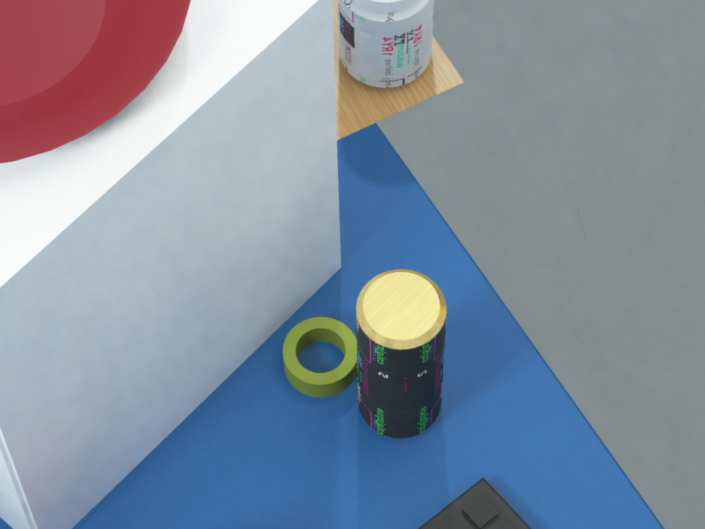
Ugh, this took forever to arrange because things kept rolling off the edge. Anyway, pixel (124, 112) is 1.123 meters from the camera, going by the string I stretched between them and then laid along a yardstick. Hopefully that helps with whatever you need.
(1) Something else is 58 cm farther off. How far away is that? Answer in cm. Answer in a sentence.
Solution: It works out to 170.3 cm.
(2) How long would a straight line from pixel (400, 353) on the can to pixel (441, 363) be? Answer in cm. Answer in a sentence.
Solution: The vector from pixel (400, 353) on the can to pixel (441, 363) has a length of 5.5 cm.
